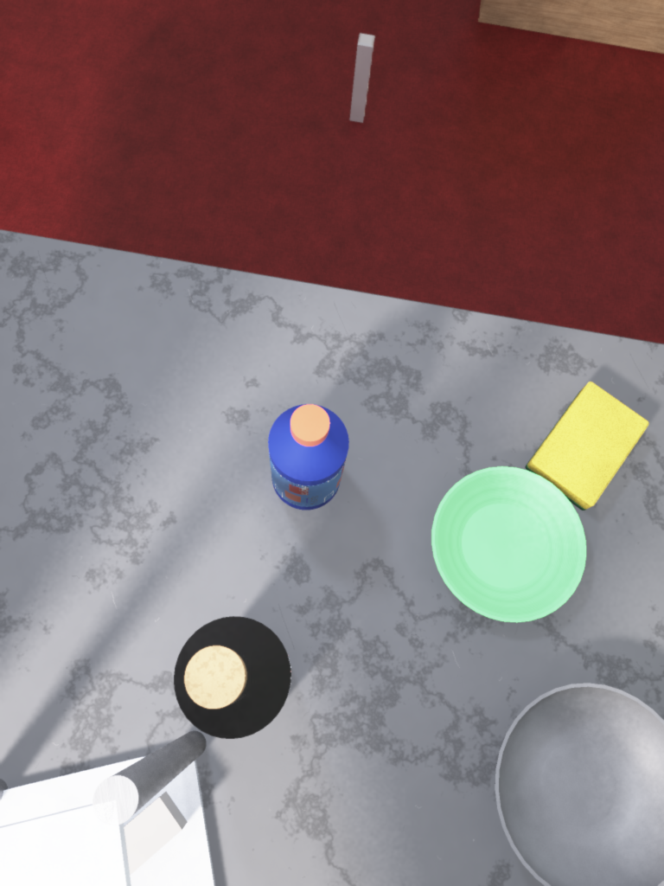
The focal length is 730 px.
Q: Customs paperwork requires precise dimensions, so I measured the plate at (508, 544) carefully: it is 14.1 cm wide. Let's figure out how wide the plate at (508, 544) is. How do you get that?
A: True span = 14.1 cm (given)
No estimate is needed, so the answer is 14.1 cm.
